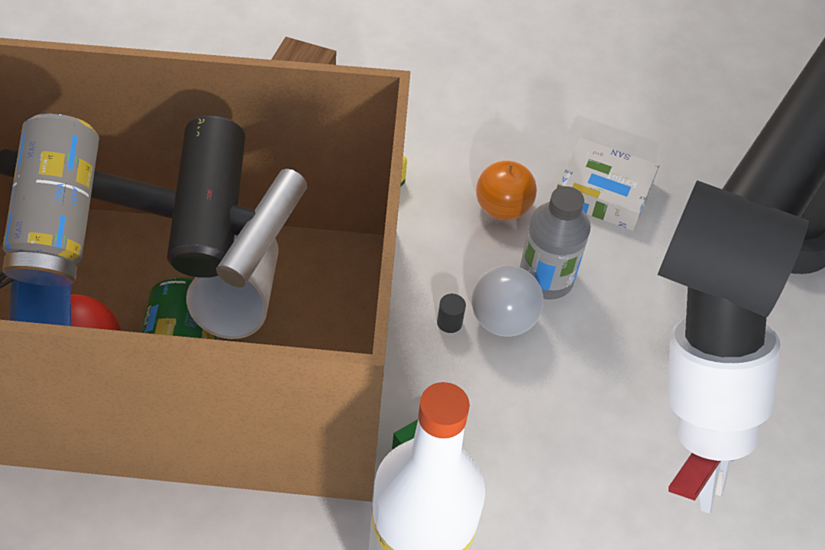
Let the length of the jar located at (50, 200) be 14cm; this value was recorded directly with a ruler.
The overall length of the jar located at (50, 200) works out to 14cm.
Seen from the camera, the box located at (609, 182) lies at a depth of 116.6cm.
